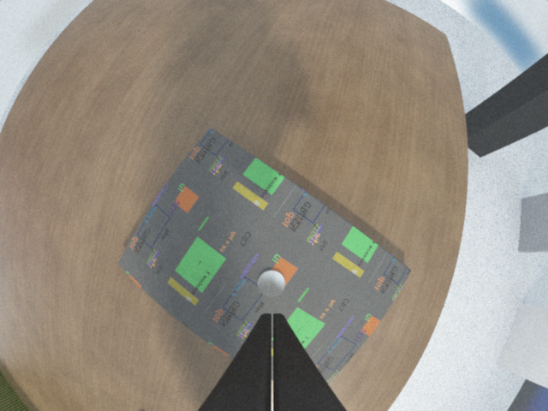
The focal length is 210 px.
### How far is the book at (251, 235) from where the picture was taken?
153 mm

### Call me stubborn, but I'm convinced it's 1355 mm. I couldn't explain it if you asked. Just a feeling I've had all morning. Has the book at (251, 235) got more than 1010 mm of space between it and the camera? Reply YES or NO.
NO

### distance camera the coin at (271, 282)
146 mm

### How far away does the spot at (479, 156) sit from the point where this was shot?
990 mm

